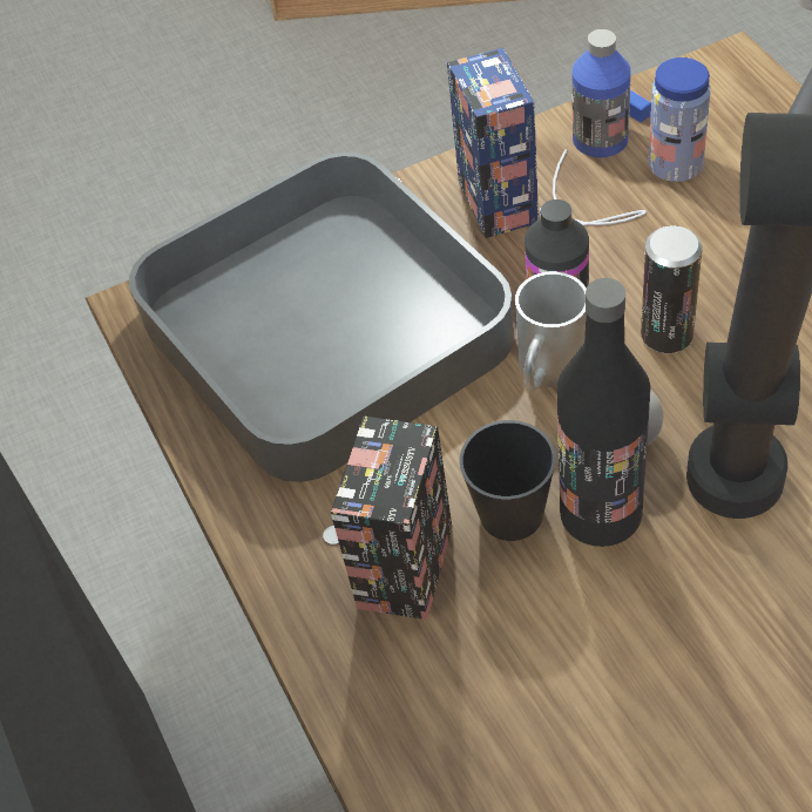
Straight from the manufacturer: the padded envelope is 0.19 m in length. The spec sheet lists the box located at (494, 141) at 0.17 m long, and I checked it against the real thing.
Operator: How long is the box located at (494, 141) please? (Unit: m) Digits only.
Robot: 0.17
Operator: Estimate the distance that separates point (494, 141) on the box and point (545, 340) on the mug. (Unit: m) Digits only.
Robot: 0.2
